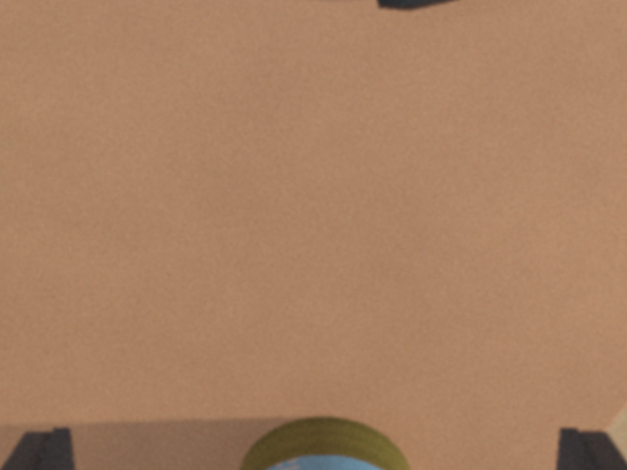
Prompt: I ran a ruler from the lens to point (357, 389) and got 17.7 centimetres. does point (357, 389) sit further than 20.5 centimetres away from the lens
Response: No.

